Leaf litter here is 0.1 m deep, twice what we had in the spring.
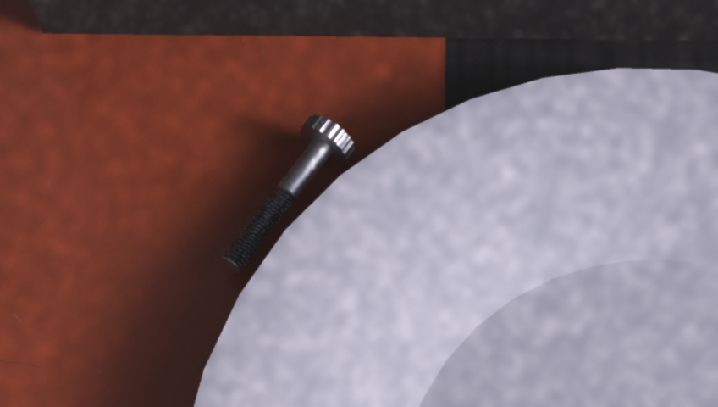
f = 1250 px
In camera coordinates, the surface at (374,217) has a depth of 0.3 m.
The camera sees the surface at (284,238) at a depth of 0.3 m.
